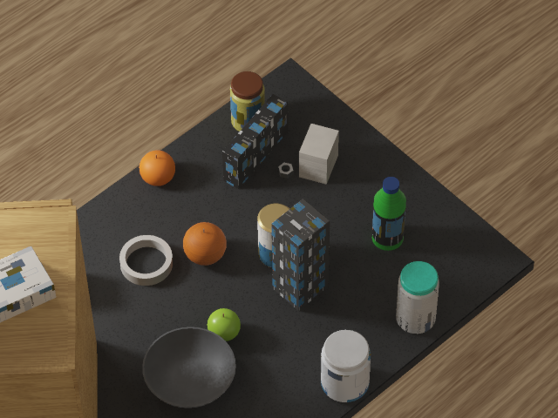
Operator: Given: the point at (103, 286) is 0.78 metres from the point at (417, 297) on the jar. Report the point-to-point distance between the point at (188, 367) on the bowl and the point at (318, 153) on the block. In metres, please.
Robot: 0.65
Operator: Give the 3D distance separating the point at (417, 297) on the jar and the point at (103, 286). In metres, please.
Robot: 0.78
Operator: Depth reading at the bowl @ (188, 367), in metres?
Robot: 4.89
